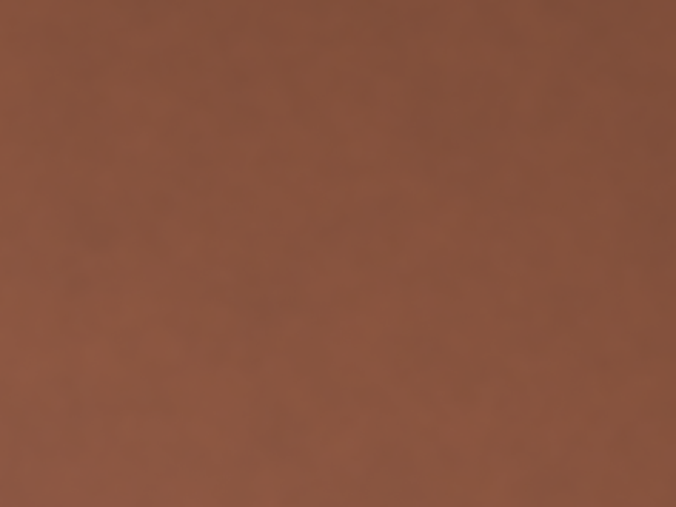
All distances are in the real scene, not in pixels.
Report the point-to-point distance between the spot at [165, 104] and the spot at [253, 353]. 0.15 m.
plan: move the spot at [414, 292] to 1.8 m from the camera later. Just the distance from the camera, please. 1.92 m.
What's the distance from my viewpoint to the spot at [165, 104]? 1.96 m.
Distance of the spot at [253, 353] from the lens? 1.91 m.
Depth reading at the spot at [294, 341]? 1.91 m.
